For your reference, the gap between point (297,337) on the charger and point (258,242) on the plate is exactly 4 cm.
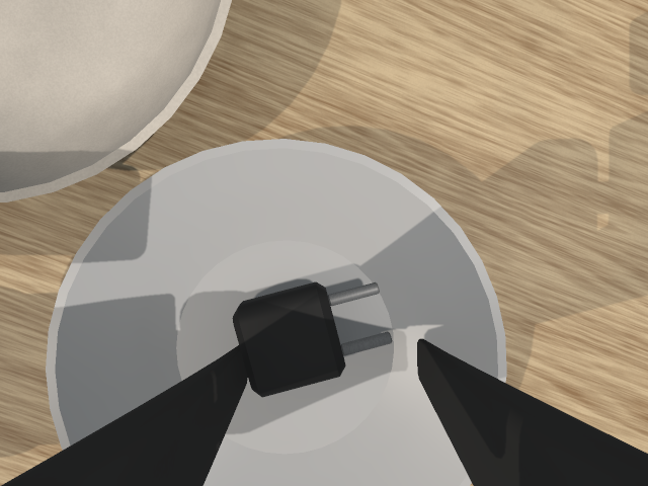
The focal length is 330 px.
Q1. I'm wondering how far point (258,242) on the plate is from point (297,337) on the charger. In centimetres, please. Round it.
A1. 4 cm

